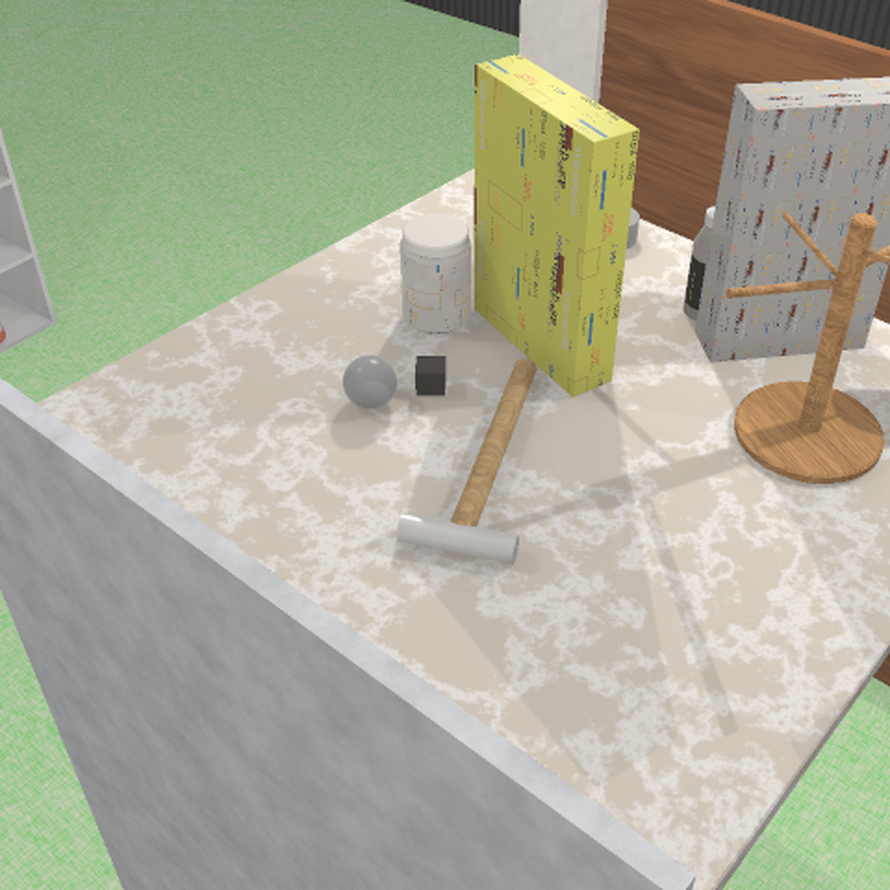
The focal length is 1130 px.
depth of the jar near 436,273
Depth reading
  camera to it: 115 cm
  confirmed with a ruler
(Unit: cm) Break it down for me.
Depth: about 115.0 cm (as stated)
Answer: 115.0 cm
